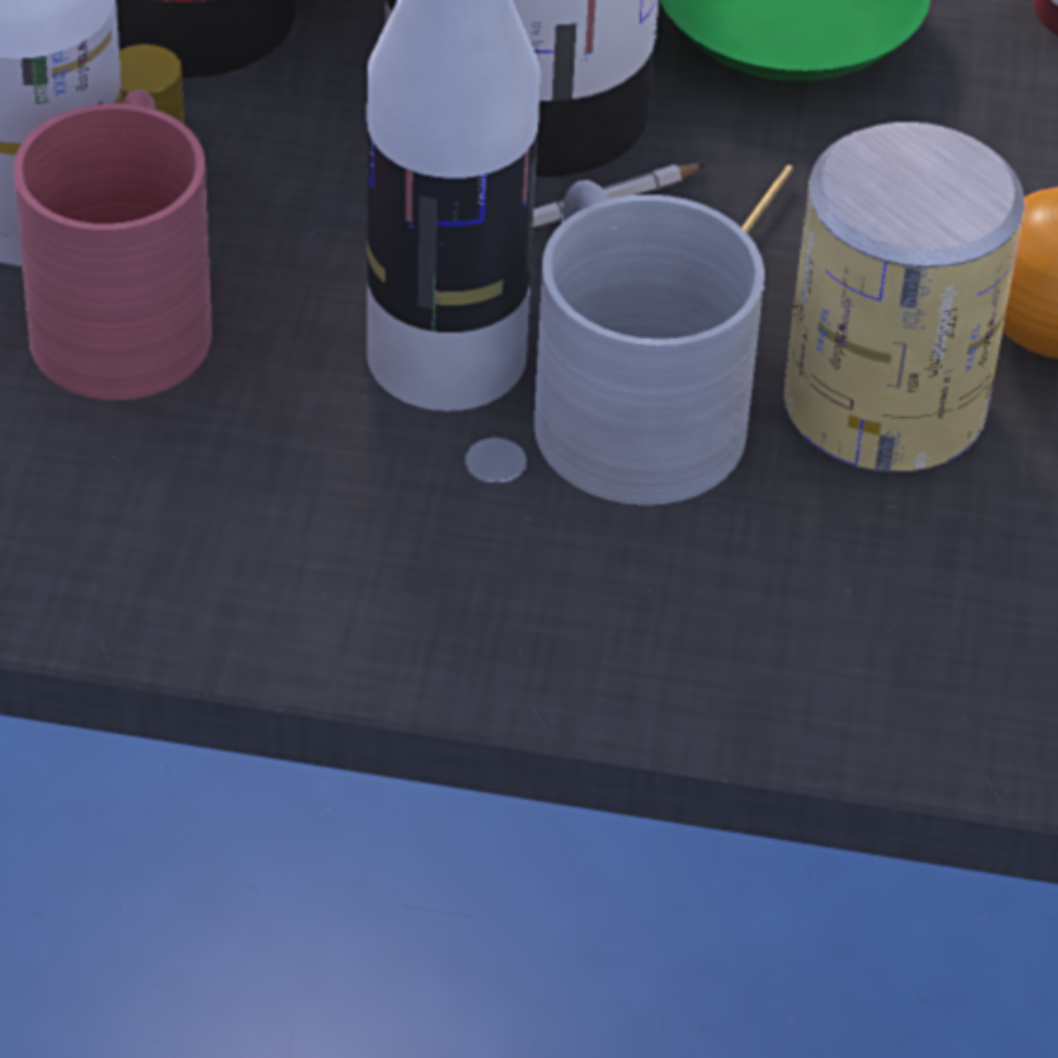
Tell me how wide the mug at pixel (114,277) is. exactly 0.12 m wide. 0.12 m
